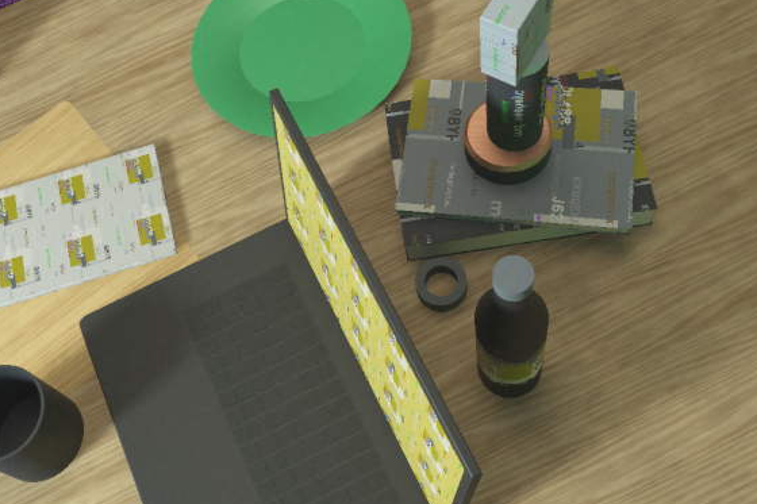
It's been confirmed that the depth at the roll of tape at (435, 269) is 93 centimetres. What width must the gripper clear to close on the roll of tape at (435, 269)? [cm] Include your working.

Depth = 93.0 cm (given)
Edges: (415, 284), (467, 284)
Size in the image = 467 - 415 = 52 px
Focal length ~ 960 px
True size = depth * size in the image / focal length = 93.0 * 52 / 960 = 5.0 cm
